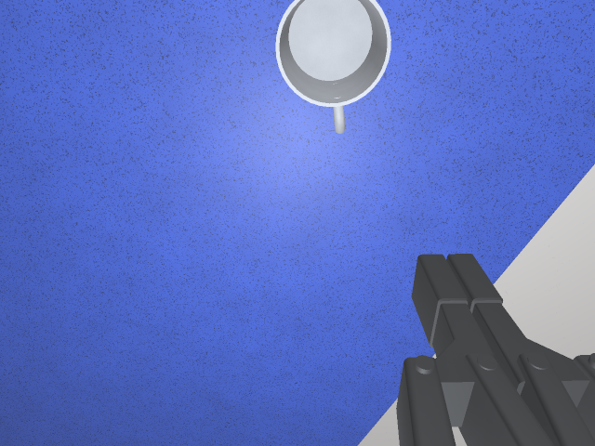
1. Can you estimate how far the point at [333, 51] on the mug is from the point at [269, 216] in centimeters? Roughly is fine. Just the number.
21
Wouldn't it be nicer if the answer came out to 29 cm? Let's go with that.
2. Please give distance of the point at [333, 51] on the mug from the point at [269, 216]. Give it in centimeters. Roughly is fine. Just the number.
21
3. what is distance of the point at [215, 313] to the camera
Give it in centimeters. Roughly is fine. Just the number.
61
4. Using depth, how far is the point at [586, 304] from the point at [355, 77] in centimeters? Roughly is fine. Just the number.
170
